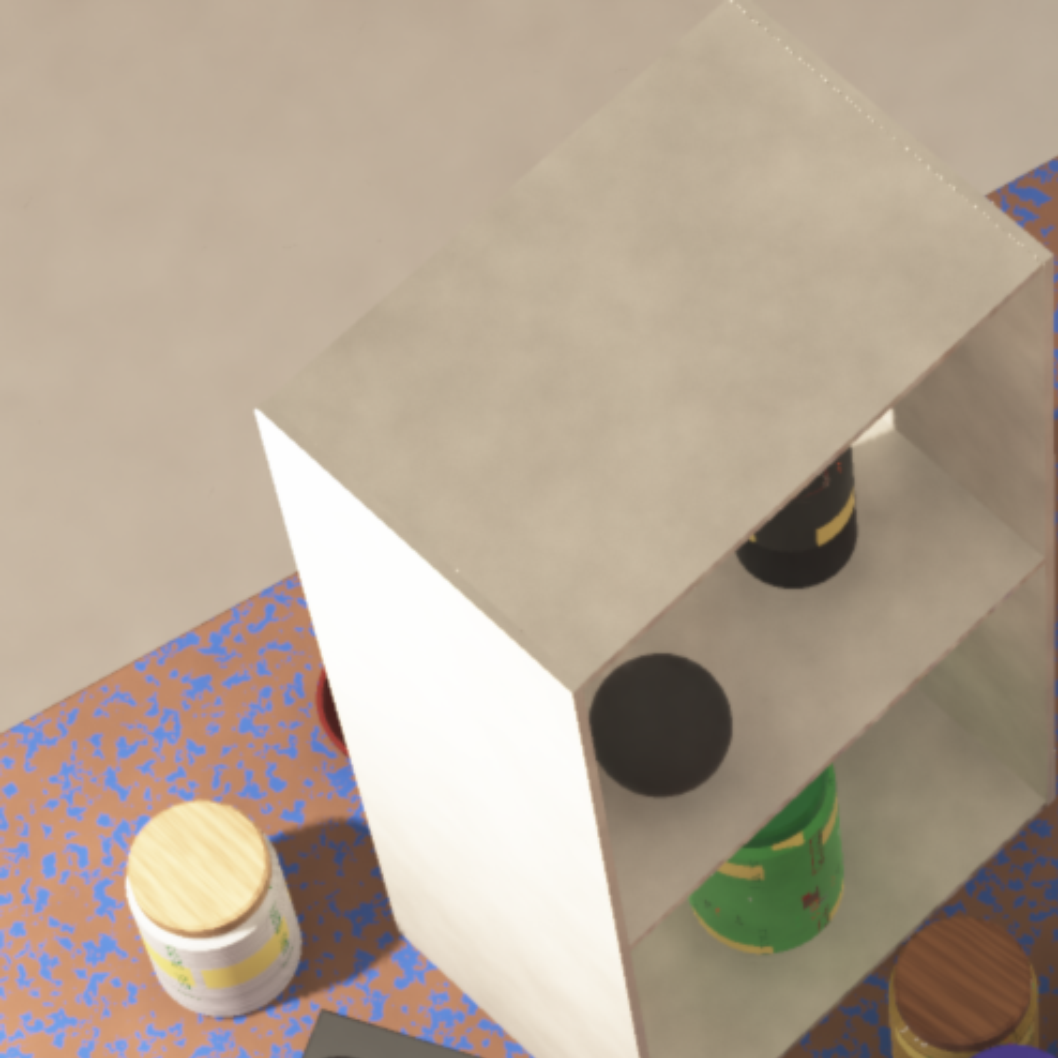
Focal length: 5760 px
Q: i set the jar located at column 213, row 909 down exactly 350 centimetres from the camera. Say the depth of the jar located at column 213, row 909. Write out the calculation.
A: Depth ≈ 350.0 cm (from the question)
There's nothing to calculate: the depth is 350.0 cm.
